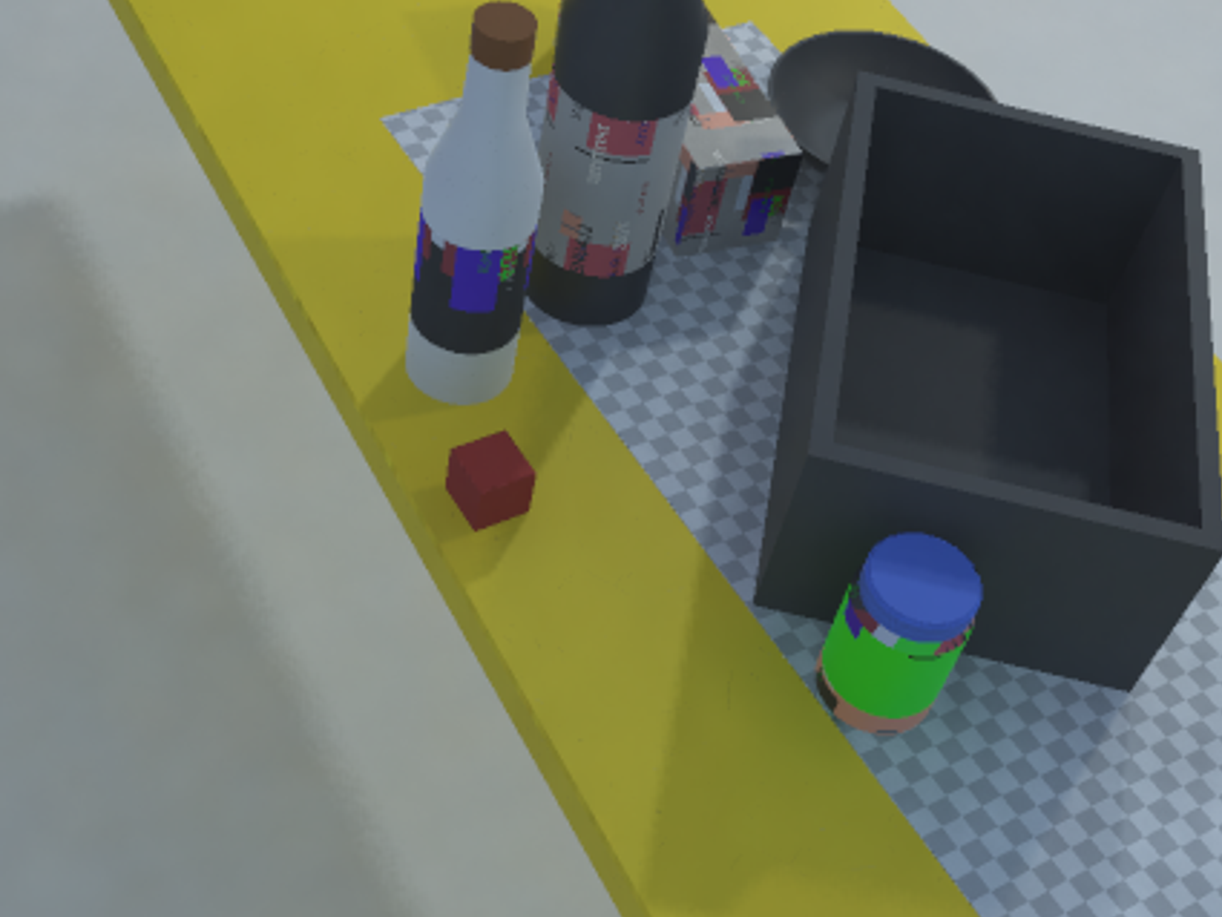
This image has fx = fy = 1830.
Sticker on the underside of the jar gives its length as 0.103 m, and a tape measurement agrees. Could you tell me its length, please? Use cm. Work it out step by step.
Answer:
Actual span ~ 10.3 cm (as stated)
Answer: 10.3 cm
